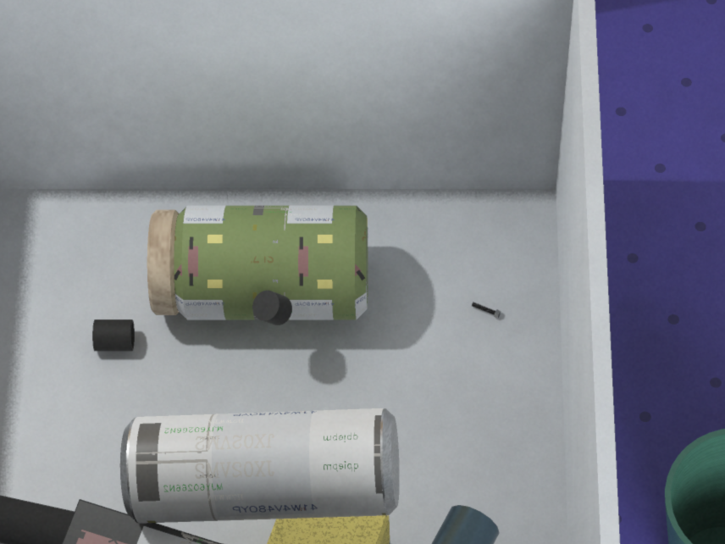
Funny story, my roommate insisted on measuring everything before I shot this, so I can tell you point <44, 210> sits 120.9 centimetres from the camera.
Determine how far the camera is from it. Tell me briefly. You said it's 120.9 centimetres.
